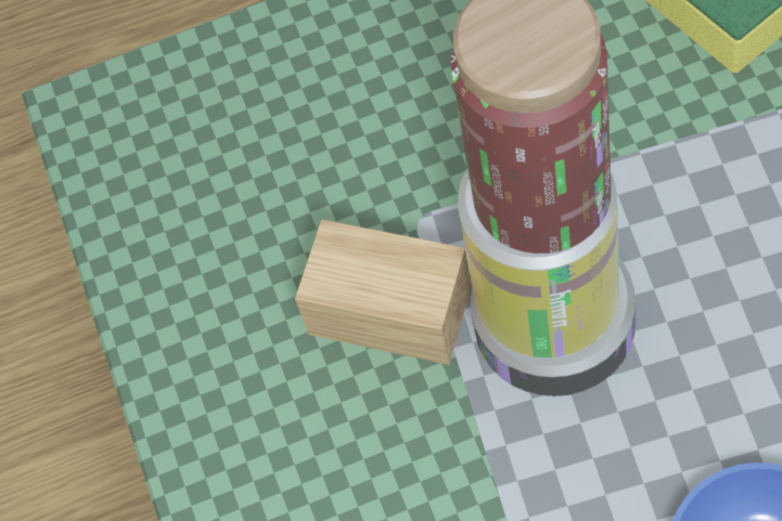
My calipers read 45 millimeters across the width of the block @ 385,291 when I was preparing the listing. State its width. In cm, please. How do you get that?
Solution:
Real size = 4.5 cm (as stated)
No estimate is needed, so the answer is 4.5 cm.
